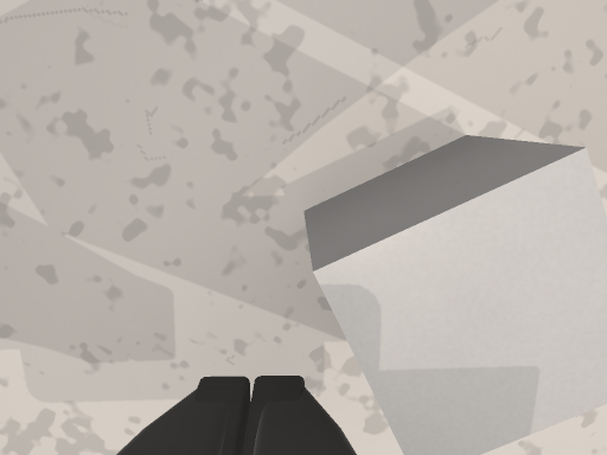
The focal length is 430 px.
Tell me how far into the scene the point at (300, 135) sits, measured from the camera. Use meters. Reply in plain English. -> It's 0.092 meters away.
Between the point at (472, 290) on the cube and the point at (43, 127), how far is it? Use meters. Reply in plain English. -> I'd say 0.089 meters.
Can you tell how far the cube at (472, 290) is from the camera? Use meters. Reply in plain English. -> Depth: 0.06 meters.
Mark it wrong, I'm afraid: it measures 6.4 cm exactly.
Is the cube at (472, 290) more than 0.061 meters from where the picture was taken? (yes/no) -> yes
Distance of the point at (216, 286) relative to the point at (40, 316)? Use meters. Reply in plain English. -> I get 0.045 meters.
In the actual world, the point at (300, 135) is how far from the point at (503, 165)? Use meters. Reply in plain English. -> 0.046 meters
